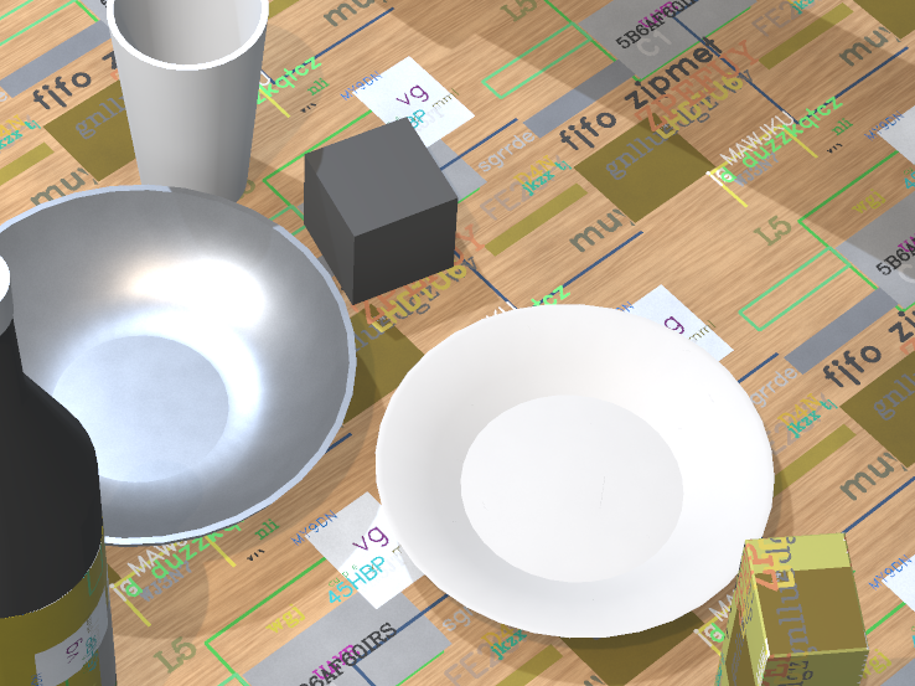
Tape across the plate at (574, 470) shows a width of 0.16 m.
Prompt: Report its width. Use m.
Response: 0.16

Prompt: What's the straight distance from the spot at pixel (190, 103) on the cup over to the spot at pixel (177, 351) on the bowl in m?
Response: 0.11

